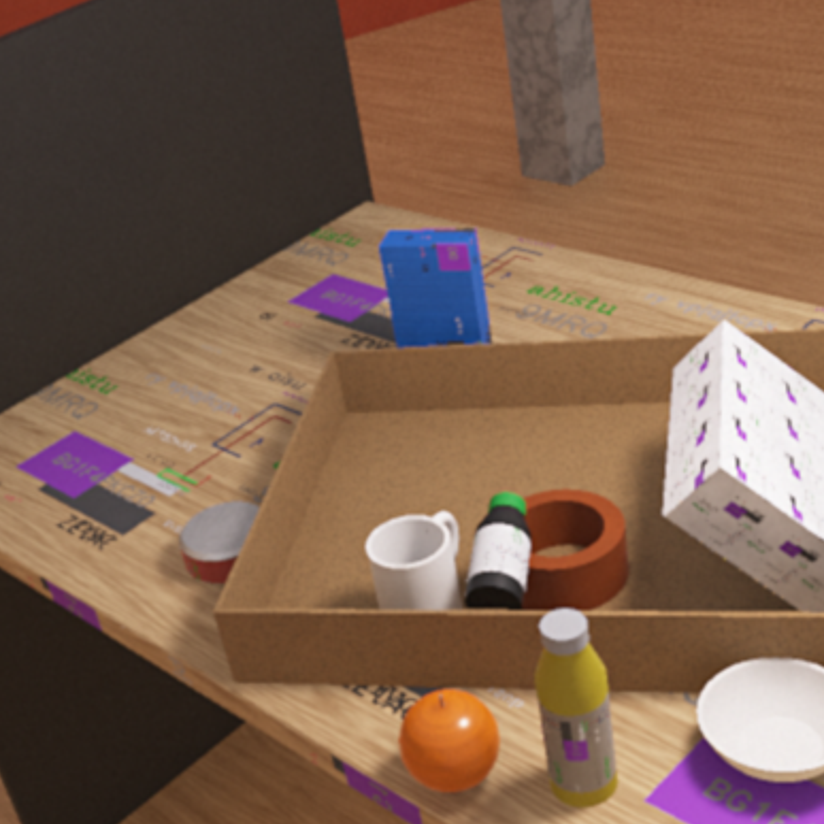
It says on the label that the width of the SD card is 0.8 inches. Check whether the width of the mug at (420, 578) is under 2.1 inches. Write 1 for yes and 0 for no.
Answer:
0
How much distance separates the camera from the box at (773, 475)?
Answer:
41.5 inches
